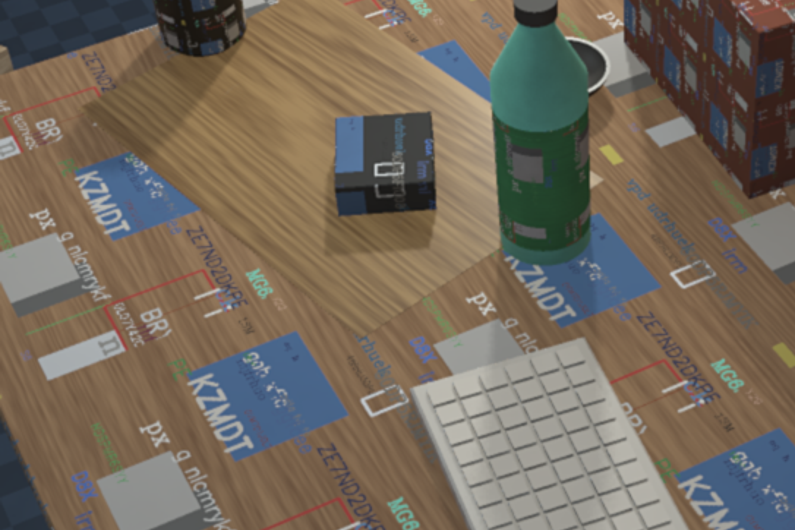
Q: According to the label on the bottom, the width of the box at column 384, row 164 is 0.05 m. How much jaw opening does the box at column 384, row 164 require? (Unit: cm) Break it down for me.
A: Physical size = 5.0 cm (as stated)
No estimate is needed, so the answer is 5.0 cm.
